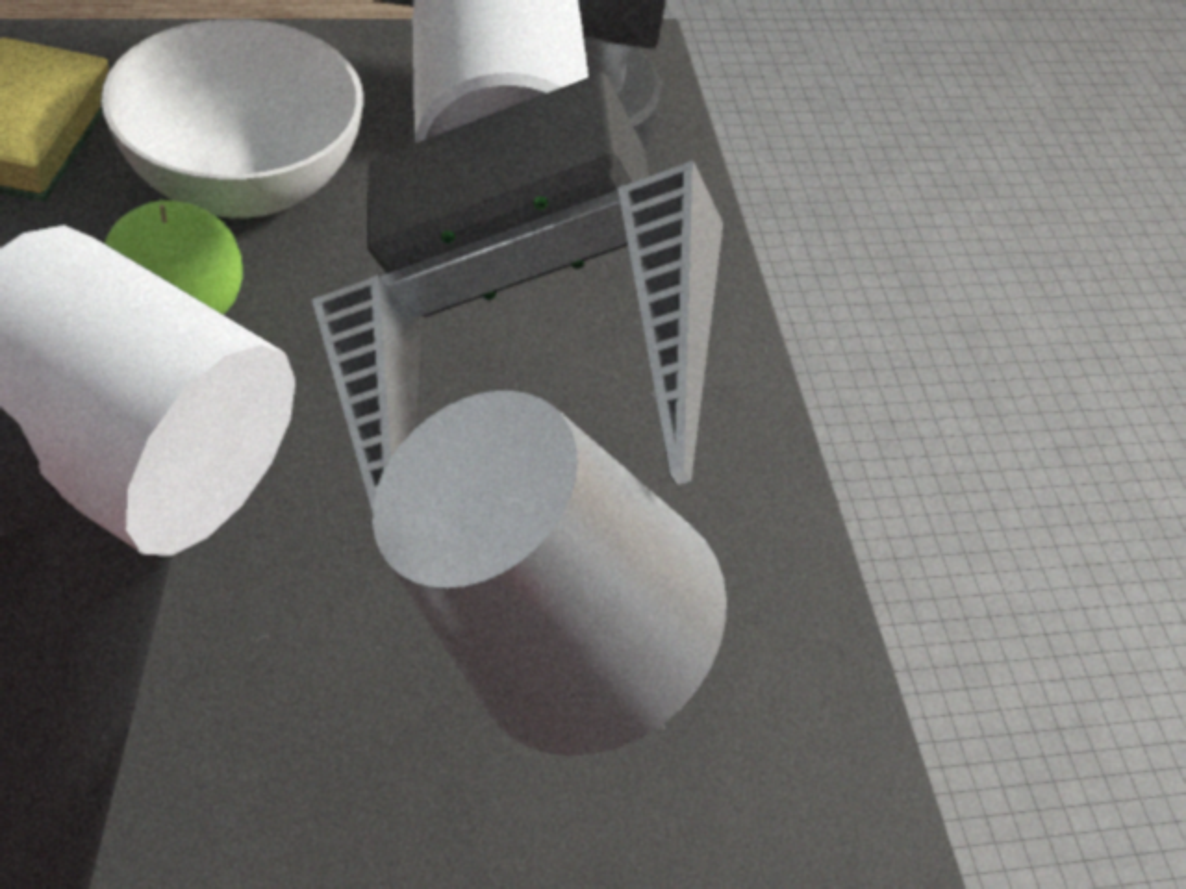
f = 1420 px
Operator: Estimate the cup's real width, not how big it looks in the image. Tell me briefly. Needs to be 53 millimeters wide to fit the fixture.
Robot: 74 millimeters wide.
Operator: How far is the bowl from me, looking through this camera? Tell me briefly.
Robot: Around 823 millimeters.
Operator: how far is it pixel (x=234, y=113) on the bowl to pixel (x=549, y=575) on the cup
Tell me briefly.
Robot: Close to 545 millimeters.
